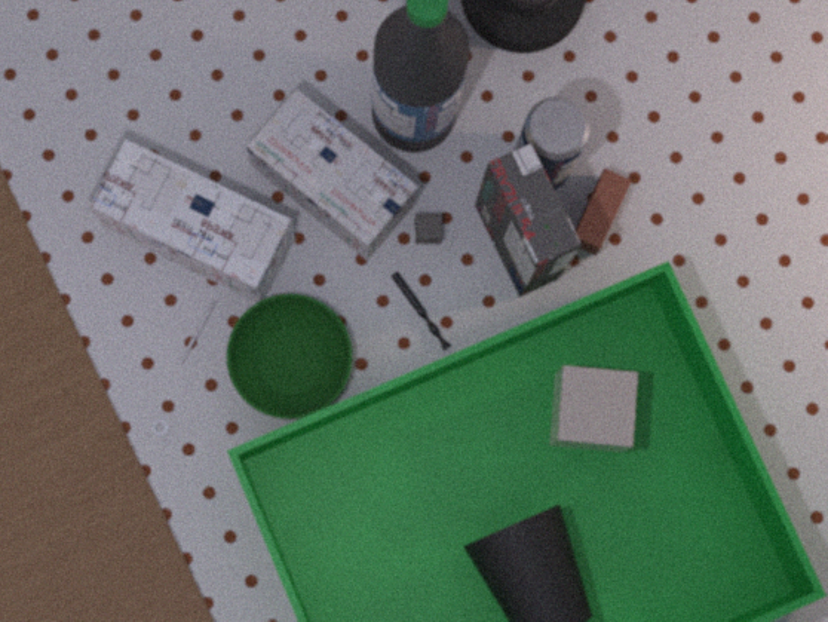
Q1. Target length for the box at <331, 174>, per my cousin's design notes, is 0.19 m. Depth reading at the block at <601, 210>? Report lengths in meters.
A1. 1.51

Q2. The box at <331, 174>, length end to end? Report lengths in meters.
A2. 0.14

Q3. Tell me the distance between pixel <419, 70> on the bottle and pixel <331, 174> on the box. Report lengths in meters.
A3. 0.16

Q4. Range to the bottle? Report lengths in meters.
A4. 1.34

